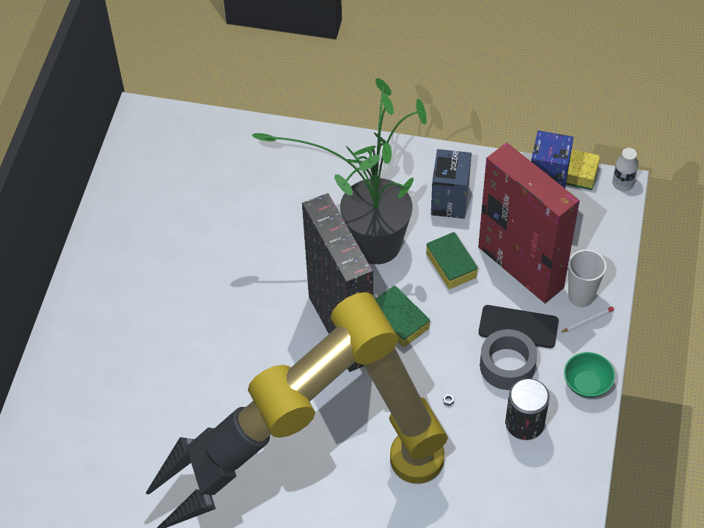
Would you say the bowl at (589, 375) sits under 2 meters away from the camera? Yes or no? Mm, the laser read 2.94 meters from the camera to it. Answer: no
